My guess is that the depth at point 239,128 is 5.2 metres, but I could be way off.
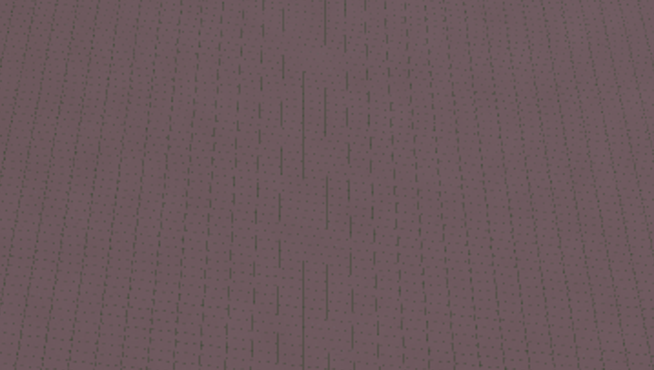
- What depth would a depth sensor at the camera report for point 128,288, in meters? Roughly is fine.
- 3.5 metres
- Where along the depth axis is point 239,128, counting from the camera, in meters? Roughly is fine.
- 3.9 metres
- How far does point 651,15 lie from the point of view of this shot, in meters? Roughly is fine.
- 4.4 metres
